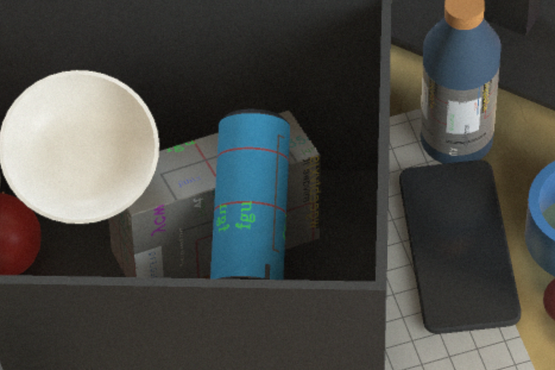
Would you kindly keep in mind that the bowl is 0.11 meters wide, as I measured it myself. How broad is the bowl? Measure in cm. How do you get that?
Real size ≈ 11.0 cm (as stated)
So the width is 11.0 cm.
